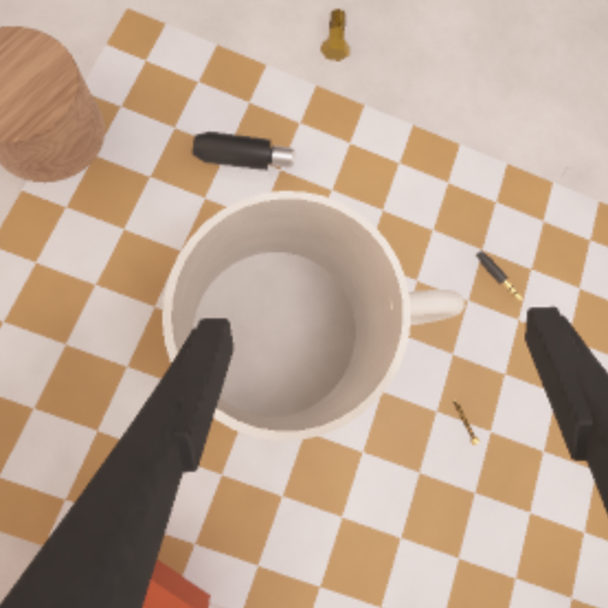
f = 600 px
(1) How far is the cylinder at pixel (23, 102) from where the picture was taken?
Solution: about 272 millimeters
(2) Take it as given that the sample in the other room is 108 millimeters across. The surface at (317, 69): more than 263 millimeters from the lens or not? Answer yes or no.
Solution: yes
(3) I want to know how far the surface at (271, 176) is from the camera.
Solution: about 339 millimeters
